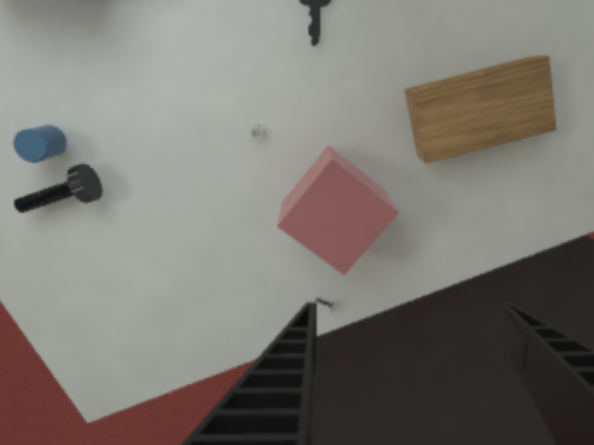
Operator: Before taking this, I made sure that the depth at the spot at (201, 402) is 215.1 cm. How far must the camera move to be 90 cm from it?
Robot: 125.1 cm
